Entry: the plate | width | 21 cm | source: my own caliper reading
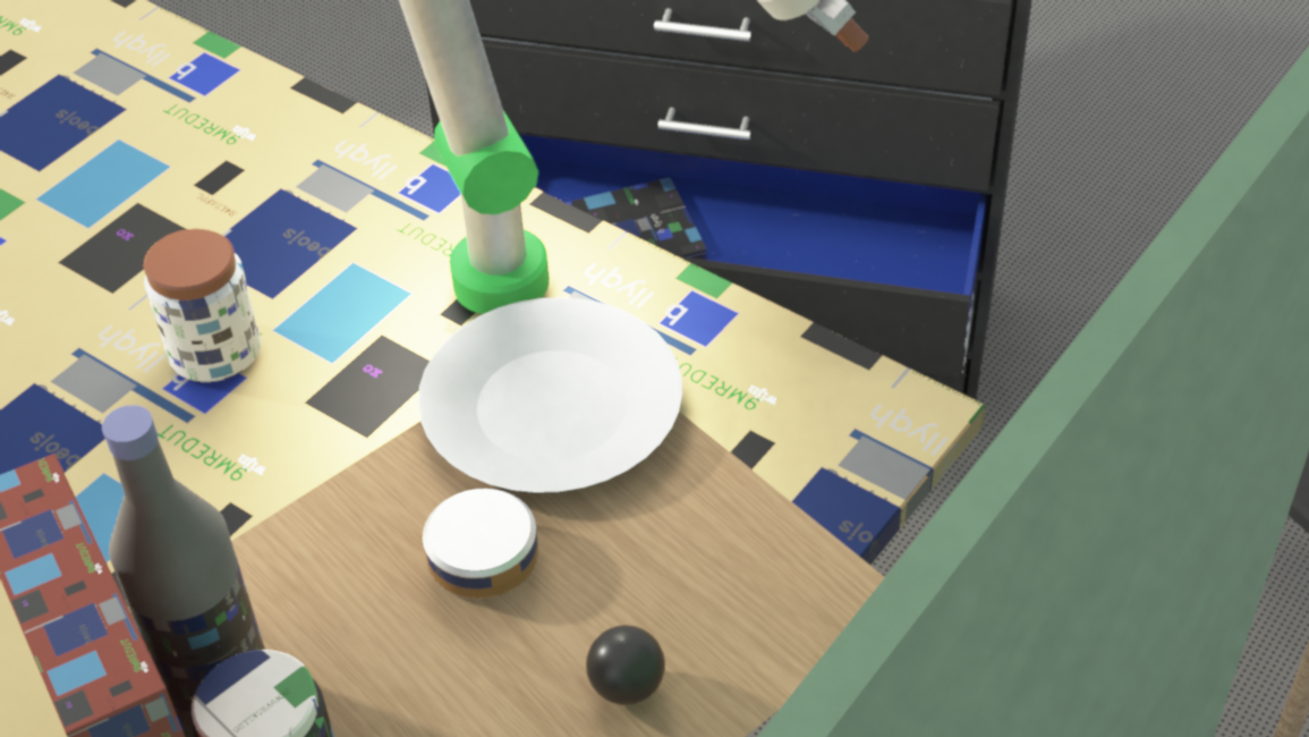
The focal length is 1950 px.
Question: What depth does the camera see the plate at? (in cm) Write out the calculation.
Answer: Real span ~ 21.0 cm, as given
Edge pixels: (418, 395), (681, 395)
Span in the image = 681 - 418 = 263 px
Depth = focal length * real span / span in the image = 1950 * 21.0 / 263 = 155.7 cm
